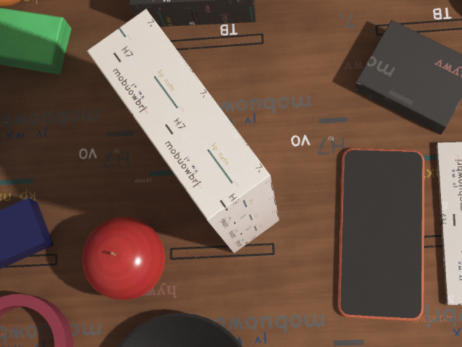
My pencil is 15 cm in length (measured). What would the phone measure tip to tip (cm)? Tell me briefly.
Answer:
15.9 cm.
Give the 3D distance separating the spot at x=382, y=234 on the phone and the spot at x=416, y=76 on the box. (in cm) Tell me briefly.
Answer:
Roughly 15.2 cm.
